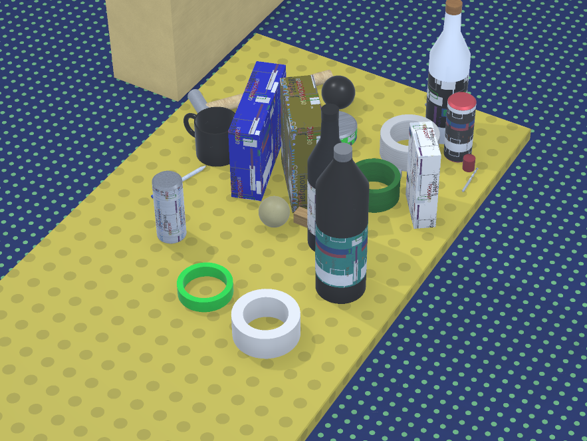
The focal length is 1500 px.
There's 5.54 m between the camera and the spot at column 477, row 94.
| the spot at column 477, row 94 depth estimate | 5.54 m |
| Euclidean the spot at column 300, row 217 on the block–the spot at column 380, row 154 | 0.34 m |
